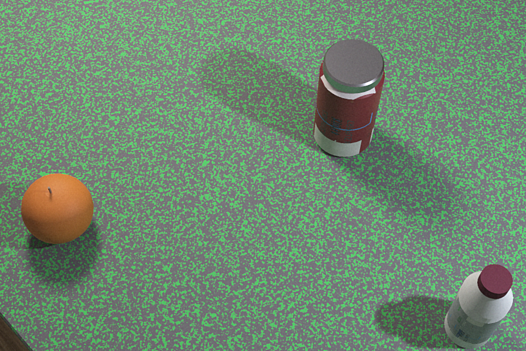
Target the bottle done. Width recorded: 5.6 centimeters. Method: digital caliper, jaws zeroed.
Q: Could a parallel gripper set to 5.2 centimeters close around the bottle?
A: no
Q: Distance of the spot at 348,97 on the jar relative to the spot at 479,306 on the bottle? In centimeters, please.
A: approximately 29.5 centimeters
